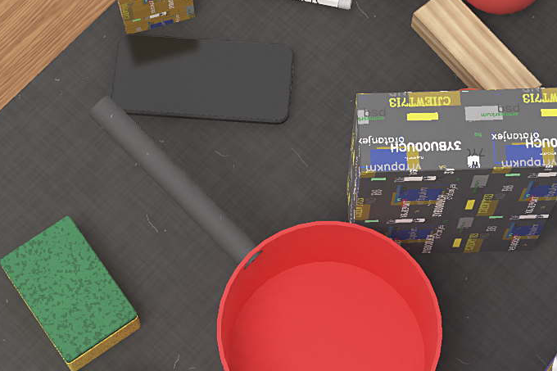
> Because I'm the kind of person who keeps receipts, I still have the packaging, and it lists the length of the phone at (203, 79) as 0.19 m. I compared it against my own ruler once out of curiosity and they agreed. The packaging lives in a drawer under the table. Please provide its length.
0.19 m
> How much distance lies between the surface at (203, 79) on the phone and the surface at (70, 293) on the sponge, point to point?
0.28 m
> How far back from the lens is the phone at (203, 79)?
1.65 m
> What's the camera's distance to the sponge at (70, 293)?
1.52 m
